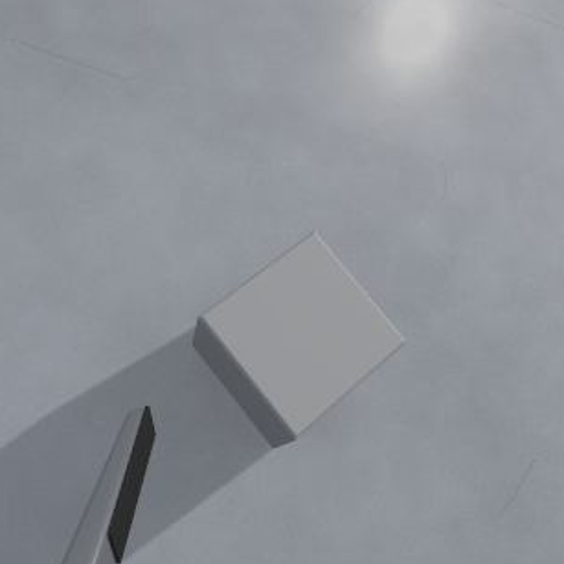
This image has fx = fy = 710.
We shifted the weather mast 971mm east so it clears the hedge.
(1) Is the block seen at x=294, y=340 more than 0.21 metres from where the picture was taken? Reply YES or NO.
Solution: NO
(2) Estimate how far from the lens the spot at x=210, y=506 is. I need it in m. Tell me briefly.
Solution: Roughly 0.188 metres.
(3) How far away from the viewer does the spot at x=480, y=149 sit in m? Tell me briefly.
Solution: About 0.23 metres.
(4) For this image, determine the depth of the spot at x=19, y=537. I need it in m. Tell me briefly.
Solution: About 0.179 metres.
